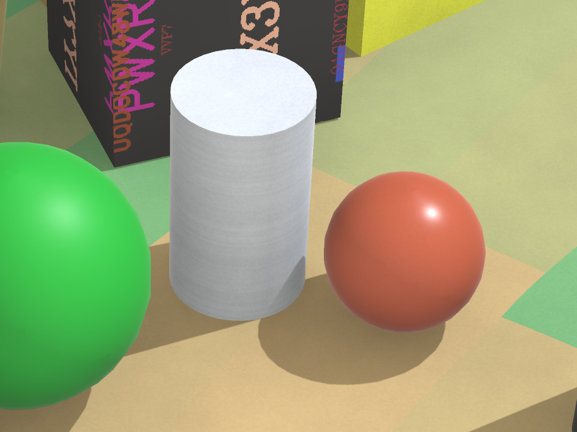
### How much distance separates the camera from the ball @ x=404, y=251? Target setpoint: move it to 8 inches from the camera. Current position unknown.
It's about 21 inches away.

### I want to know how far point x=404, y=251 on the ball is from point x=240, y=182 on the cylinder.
I'd say 2 inches.

